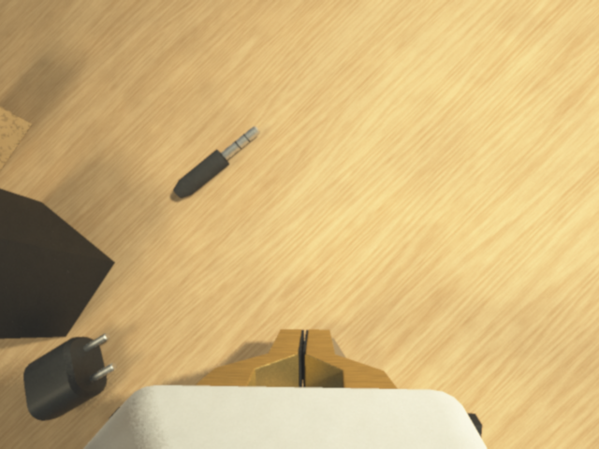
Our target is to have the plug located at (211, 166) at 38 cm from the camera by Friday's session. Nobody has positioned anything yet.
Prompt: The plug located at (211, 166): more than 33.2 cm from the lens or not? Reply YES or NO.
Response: NO.

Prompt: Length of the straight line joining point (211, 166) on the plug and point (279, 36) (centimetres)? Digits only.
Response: 11.3

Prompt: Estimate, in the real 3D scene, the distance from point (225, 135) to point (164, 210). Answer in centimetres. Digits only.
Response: 6.8

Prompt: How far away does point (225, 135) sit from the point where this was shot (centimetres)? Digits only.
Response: 25.1

